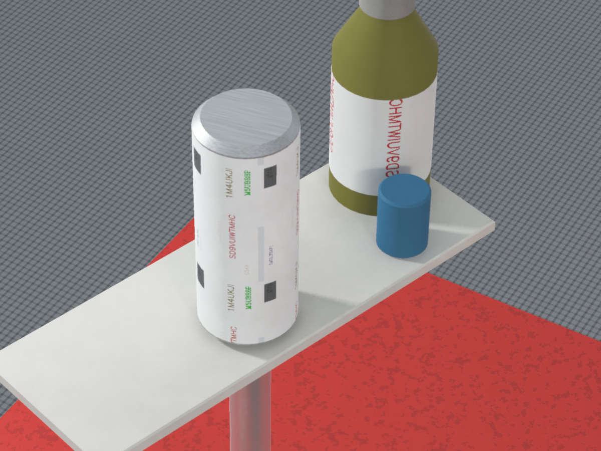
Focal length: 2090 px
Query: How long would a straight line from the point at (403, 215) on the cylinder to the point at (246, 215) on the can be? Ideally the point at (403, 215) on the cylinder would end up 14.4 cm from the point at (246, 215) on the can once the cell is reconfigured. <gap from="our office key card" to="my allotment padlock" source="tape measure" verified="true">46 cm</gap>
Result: 12.5 cm
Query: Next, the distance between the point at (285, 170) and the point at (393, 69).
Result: Estimated: 11.7 cm.
